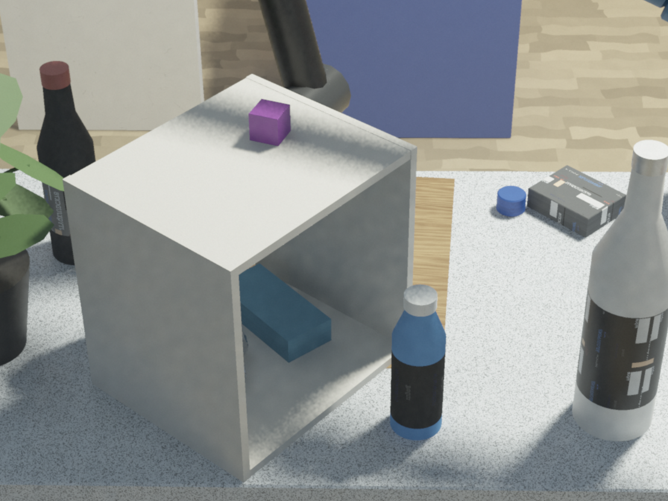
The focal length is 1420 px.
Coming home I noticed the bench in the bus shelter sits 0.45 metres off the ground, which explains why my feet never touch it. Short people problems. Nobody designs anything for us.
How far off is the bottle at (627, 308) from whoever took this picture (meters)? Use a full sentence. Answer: The camera is separated from the bottle at (627, 308) by 1.25 metres.
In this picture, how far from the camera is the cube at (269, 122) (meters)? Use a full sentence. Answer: The cube at (269, 122) has a depth from the camera of 1.29 metres.
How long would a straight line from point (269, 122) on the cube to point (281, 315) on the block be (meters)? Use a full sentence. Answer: The 3D distance between point (269, 122) on the cube and point (281, 315) on the block comes to 0.23 metres.
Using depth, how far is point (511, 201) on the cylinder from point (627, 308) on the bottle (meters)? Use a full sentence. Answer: The vector from point (511, 201) on the cylinder to point (627, 308) on the bottle has a length of 0.39 metres.
